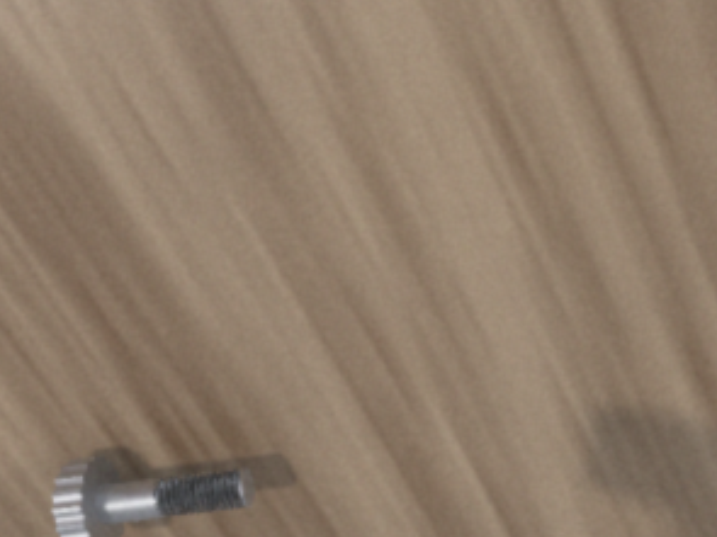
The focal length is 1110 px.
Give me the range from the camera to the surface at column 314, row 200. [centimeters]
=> 19.7 cm
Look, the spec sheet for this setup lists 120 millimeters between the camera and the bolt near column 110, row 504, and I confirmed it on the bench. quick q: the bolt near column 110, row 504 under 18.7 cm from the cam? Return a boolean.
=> True
